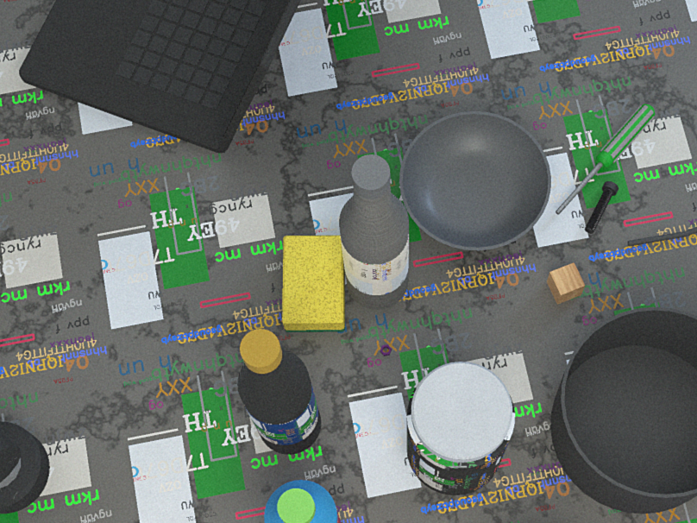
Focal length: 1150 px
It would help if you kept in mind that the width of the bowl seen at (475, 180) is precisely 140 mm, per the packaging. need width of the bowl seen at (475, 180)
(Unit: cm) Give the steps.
Physical span = 14.0 cm, as given
Answer: 14.0 cm
